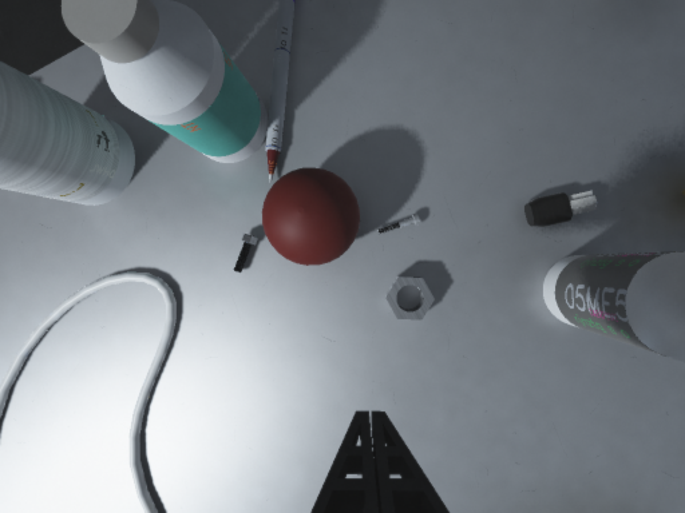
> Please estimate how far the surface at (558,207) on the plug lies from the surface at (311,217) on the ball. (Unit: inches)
5.8
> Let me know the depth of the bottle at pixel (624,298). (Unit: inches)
5.8
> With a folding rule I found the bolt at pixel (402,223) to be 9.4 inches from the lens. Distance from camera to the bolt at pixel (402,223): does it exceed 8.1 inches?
yes
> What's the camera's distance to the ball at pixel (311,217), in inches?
7.5
